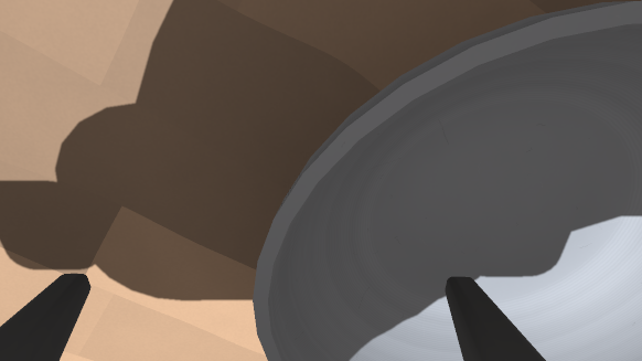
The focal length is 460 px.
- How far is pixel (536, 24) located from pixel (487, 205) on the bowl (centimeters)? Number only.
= 6.3
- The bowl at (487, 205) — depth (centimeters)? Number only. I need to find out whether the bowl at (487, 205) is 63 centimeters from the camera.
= 11.8
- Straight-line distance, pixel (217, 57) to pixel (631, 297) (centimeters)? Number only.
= 12.5
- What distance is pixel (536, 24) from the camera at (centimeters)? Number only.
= 6.3
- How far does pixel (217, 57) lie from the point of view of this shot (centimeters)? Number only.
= 9.8
